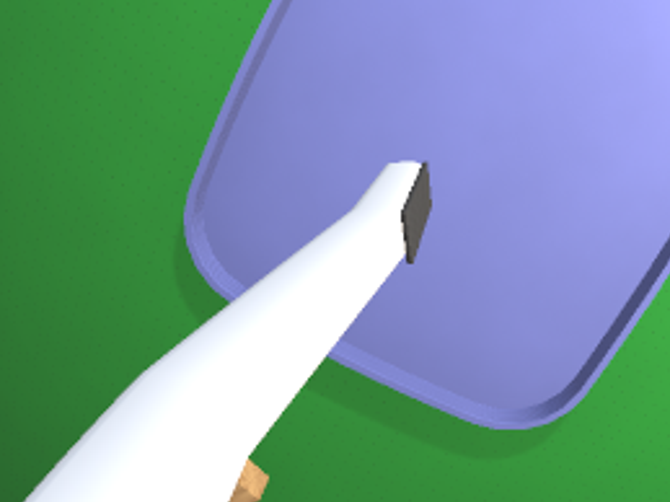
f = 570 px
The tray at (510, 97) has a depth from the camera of 267 mm.
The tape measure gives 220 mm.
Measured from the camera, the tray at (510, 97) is 220 mm away.
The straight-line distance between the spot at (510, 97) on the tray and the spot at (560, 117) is 23 mm.
